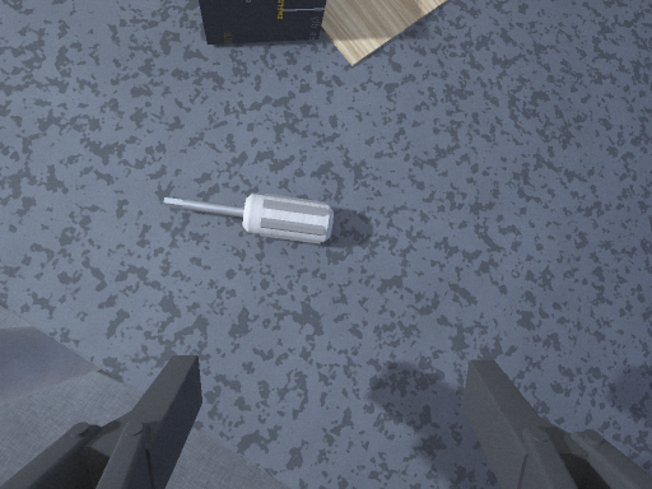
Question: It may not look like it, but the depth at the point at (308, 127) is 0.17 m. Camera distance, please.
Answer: 0.17 m

